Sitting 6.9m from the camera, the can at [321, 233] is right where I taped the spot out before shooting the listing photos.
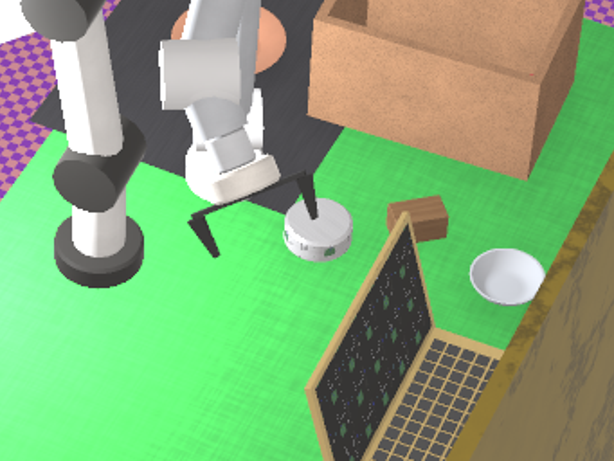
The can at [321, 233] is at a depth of 6.9m.
